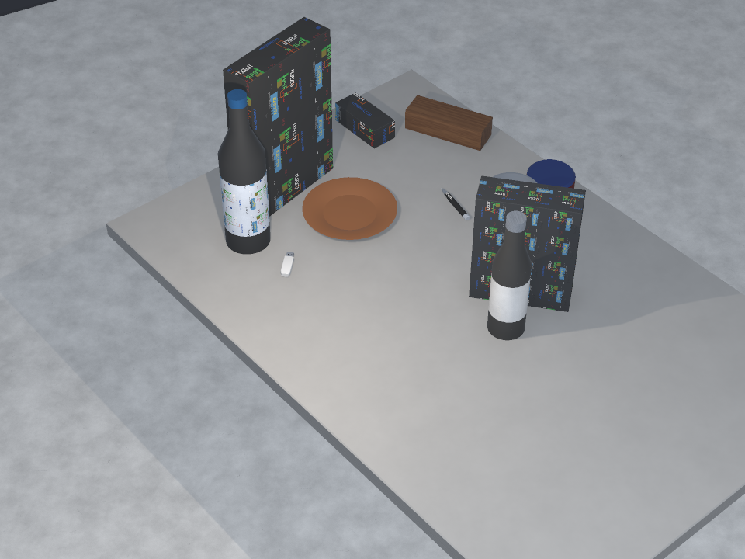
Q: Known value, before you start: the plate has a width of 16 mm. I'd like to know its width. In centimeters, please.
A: Roughly 16 cm. The 16 mm figure must have the wrong number or unit.
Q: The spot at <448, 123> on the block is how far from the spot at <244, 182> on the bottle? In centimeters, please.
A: 47 cm
